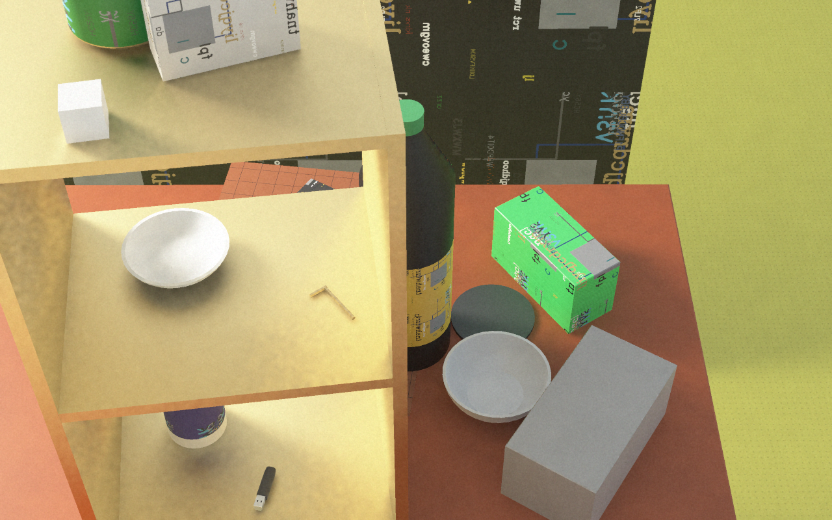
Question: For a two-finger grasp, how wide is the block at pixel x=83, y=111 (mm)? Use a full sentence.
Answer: The true width of the block at pixel x=83, y=111 is 28 mm.

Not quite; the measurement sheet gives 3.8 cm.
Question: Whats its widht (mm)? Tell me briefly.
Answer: The width of the block at pixel x=83, y=111 is 38 mm.

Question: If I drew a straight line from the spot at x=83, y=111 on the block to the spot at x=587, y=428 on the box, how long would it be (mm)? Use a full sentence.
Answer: From the spot at x=83, y=111 on the block to the spot at x=587, y=428 on the box it is 769 mm.

